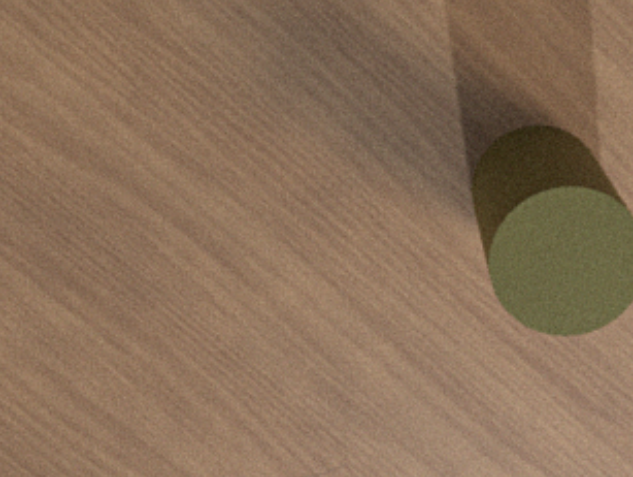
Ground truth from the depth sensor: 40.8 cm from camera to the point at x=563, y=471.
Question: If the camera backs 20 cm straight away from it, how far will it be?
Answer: Going by the figure you gave, it's 60.8 cm.

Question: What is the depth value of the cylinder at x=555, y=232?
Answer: 31.1 cm.

